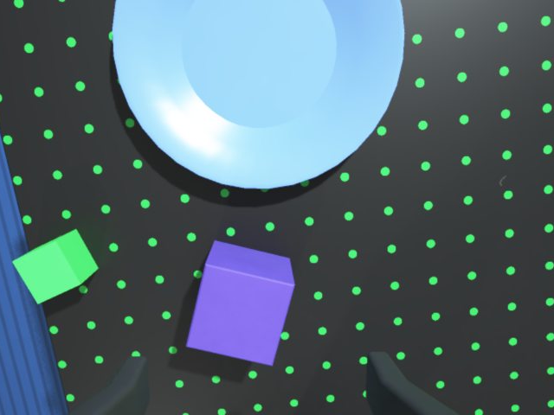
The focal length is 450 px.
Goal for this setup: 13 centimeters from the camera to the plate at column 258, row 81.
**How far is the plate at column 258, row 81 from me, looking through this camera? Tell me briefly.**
31 centimeters, roughly.

